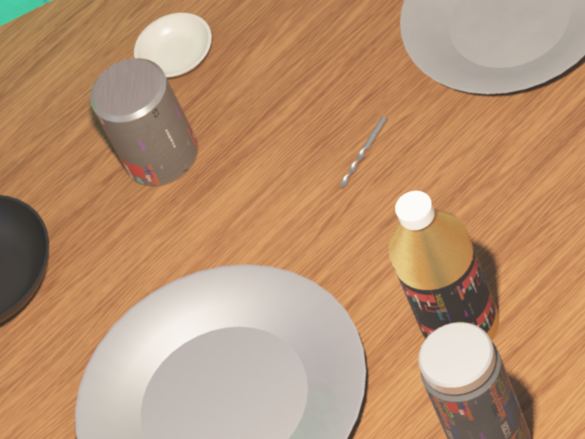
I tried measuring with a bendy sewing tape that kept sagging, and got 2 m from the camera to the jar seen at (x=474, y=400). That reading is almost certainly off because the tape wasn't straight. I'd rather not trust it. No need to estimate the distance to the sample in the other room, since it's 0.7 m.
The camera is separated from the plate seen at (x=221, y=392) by 2.4 m.
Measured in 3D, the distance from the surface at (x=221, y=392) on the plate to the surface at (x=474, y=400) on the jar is 0.3 m.
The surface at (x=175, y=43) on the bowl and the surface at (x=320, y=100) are 0.2 m apart.
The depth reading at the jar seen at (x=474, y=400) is 2.1 m.
